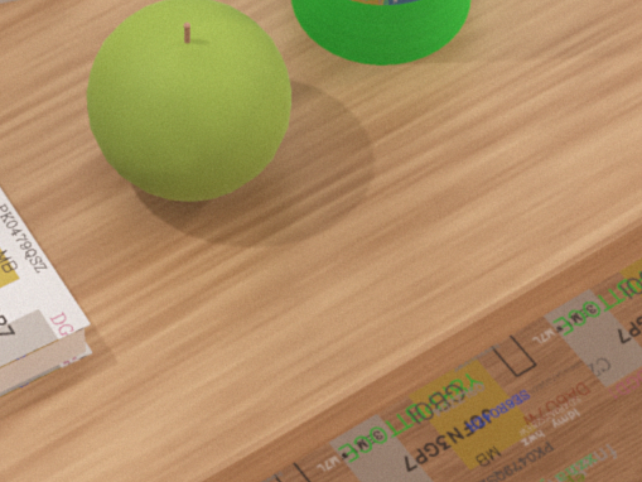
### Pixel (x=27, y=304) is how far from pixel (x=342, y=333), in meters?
It's about 0.12 m.

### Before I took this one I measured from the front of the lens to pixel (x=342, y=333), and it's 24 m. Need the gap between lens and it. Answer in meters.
It looks closer to 1.38 m, so I'd double-check that 24 m.

